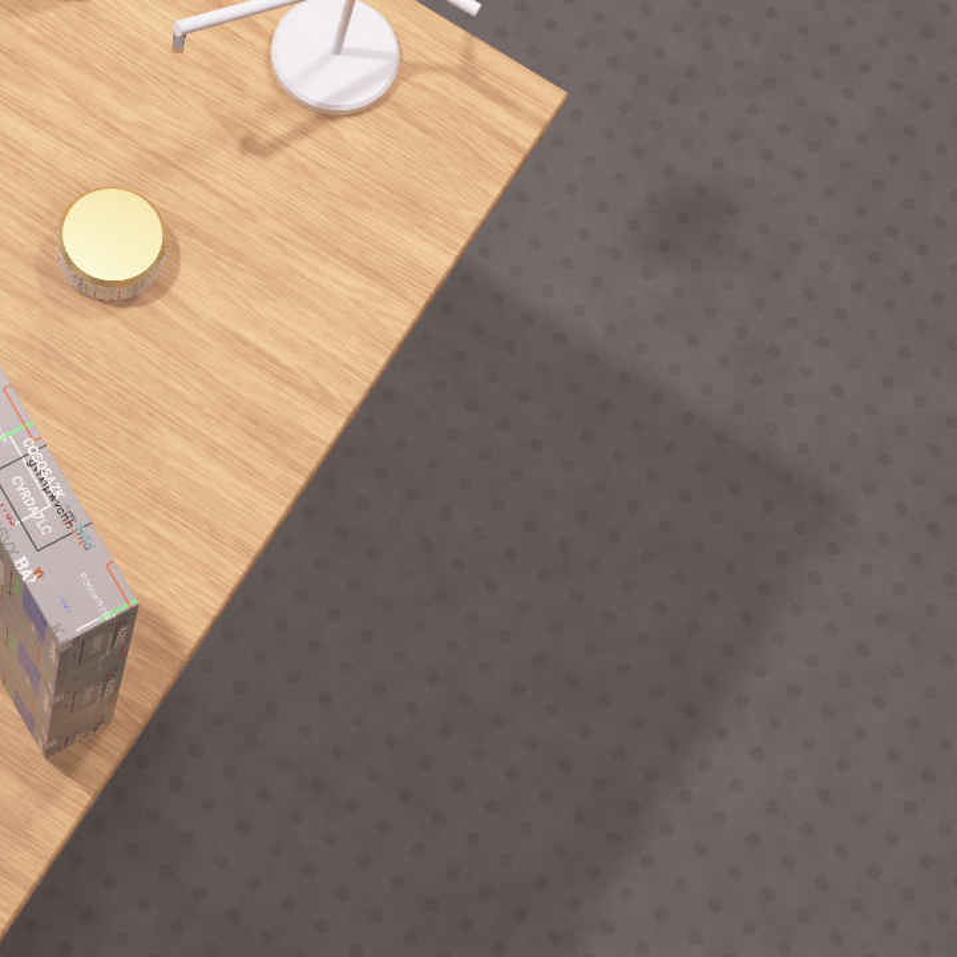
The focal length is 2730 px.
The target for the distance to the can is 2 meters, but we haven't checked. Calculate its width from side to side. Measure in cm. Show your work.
Depth ≈ 210.1 cm
Endpoints: (57, 243), (166, 243)
Span in the image = 166 − 57 = 109 px
True span = depth × span in the image / focal length = 210.1 × 109 / 2730 = 8.4 cm
